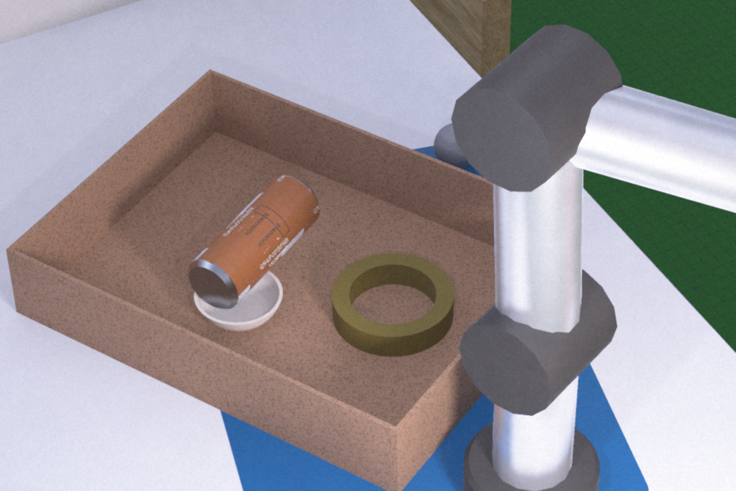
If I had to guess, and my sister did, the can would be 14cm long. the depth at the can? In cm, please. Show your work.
Physical size ≈ 14.0 cm
Edge pixels: (200, 296), (308, 187)
Size in the image = √((308 - 200)² + (296 - 187)²) = 153 px
Focal length ≈ 2160 px
Depth = focal length · physical size / size in the image = 2160 · 14.0 / 153 = 197.6 cm
